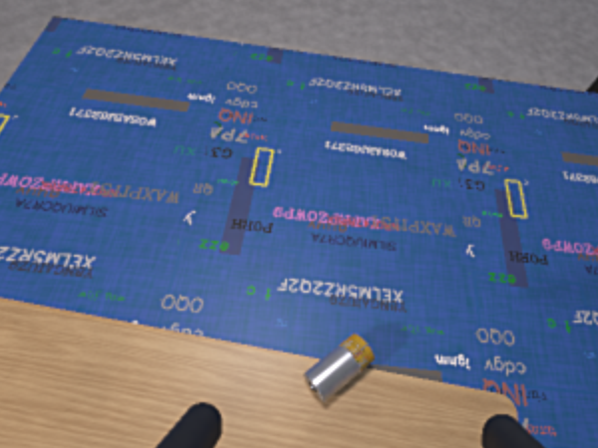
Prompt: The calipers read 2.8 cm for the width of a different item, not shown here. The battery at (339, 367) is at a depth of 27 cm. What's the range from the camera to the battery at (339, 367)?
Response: Based on your figure, 27 cm.

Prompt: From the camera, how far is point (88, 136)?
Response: 44.5 cm.

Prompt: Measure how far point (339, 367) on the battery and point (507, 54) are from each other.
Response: It comes to 233.5 cm.

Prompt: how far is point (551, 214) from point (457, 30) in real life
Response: It comes to 213.1 cm.

